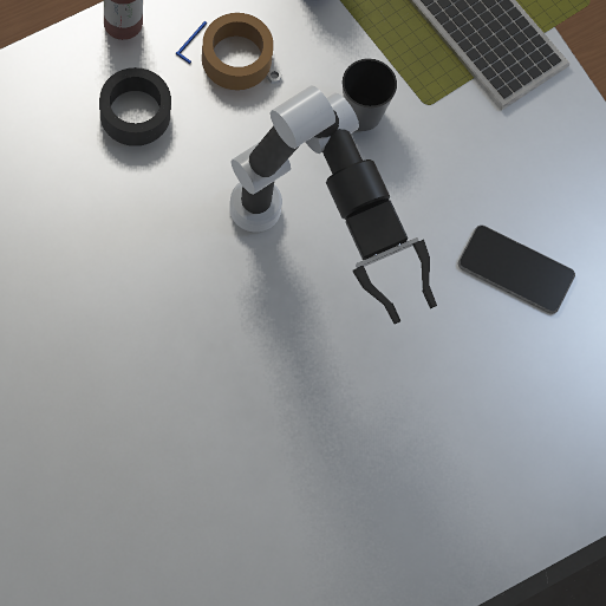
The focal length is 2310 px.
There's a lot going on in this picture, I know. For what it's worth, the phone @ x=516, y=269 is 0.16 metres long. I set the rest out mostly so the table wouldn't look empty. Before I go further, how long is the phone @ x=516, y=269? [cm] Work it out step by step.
Physical span = 16.0 cm (from the question)
Answer: 16.0 cm
